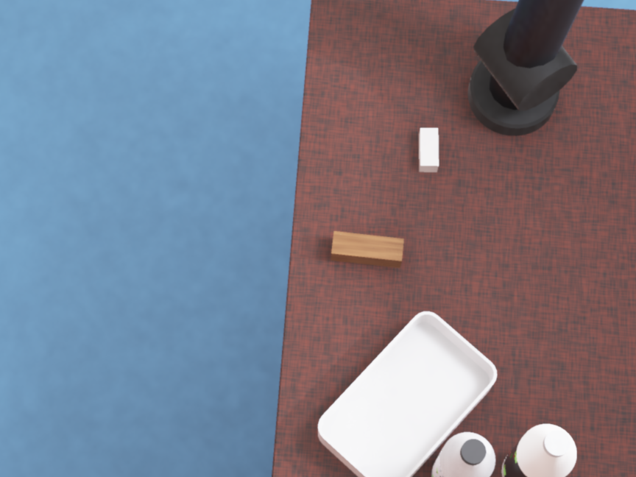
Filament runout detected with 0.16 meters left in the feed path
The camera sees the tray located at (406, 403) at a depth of 1.83 meters.
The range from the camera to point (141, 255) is 2.73 meters.
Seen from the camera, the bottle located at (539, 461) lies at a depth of 1.64 meters.
